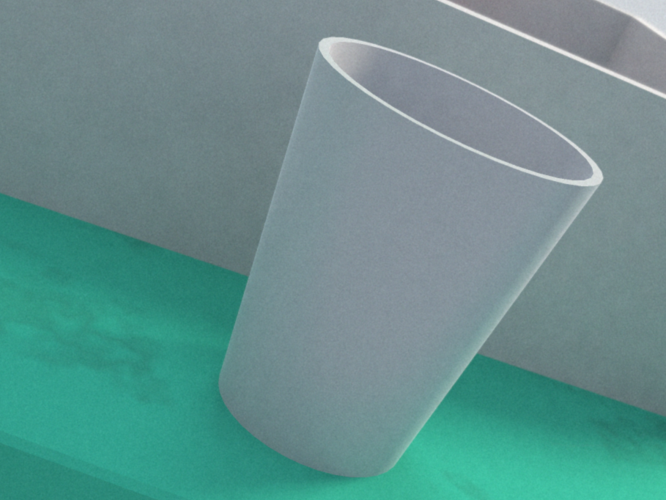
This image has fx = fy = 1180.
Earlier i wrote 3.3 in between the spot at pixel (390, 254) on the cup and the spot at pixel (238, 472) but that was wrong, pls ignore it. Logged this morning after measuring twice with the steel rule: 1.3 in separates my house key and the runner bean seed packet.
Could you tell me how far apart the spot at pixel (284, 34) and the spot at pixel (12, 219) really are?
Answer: approximately 4.4 in
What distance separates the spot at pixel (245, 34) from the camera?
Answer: approximately 15.7 in
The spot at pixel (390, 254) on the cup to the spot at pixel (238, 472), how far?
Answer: approximately 2.9 in
